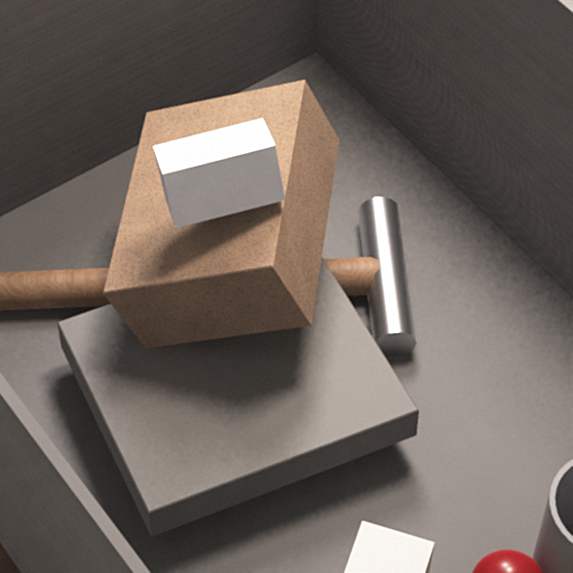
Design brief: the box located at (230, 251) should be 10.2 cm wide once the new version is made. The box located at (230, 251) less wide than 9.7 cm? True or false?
false

